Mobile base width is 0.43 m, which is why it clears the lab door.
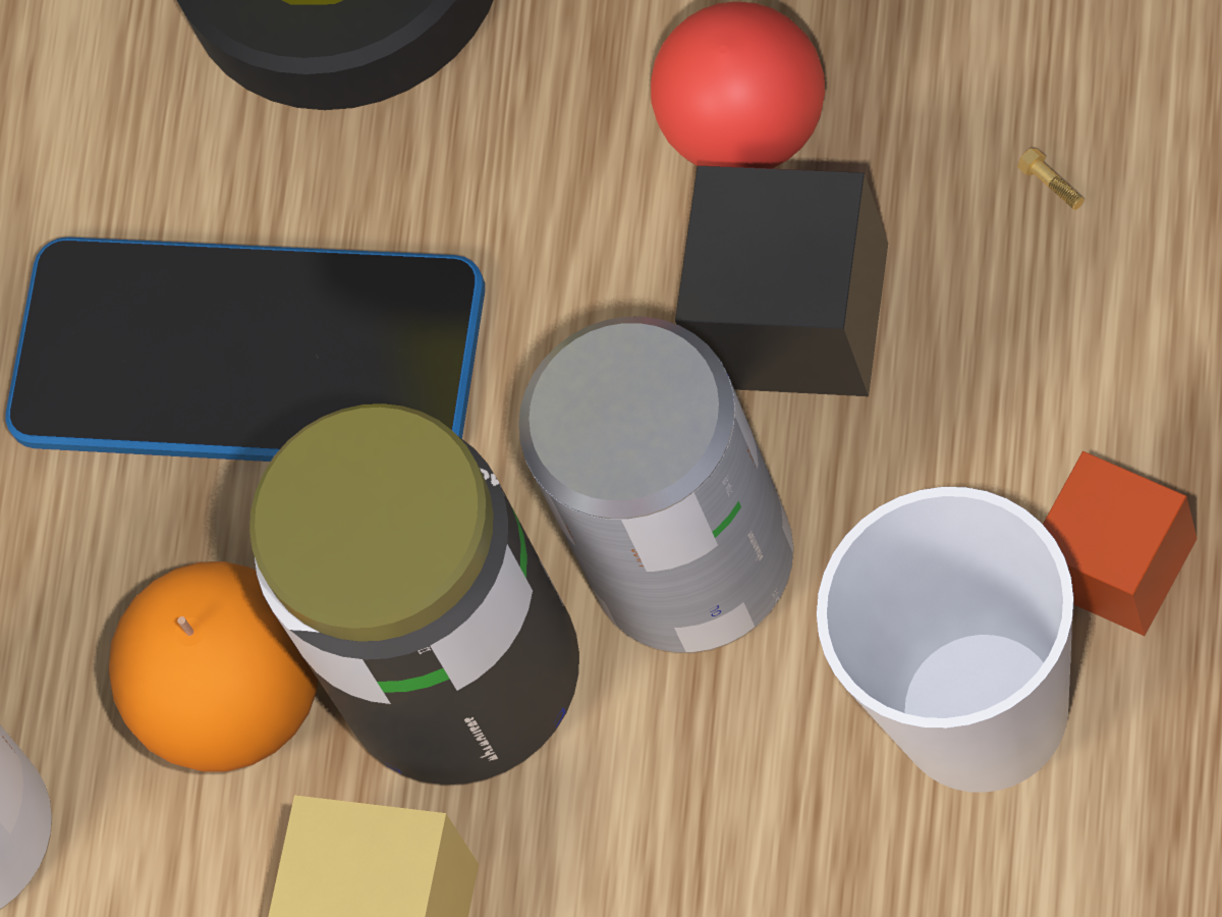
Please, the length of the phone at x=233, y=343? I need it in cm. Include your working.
Distance ≈ 185.9 cm
Edge pixels: (19, 342), (474, 363)
Span in the image = √((474 − 19)² + (363 − 342)²) = 455 px
Focal length ≈ 5660 px
Physical span = distance × span in the image / focal length = 185.9 × 455 / 5660 = 14.9 cm
